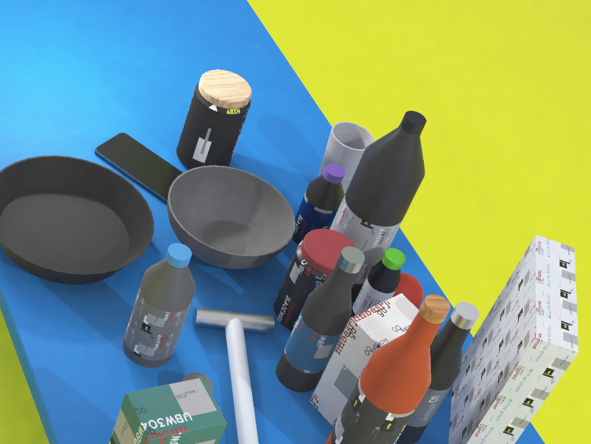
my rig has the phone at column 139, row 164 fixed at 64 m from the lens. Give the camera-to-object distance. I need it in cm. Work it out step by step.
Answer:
64 m can't be right, so I'll go by the picture.
True size ≈ 12.8 cm
Endpoints: (106, 140), (170, 186)
Size in the image = √((170 - 106)² + (186 - 140)²) = 79 px
Focal length ≈ 1210 px
Distance = focal length × true size / size in the image = 1210 × 12.8 / 79 = 196.1 cm
